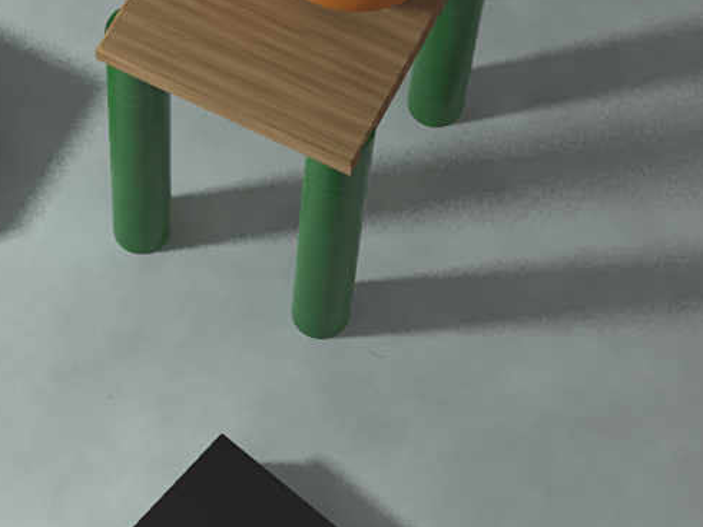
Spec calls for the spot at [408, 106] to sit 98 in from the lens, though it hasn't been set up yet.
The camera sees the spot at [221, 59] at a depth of 39 in.
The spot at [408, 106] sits 45 in from the camera.
